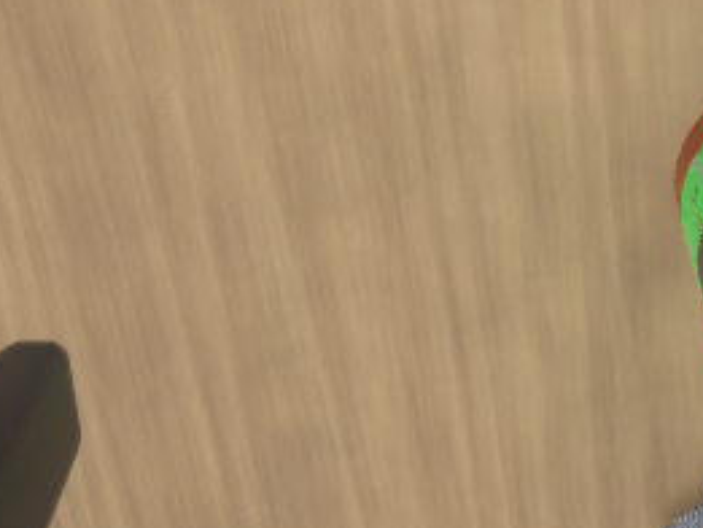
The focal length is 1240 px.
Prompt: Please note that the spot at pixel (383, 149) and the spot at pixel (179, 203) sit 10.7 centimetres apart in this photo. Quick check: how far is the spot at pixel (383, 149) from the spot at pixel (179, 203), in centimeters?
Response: 10.7 centimetres

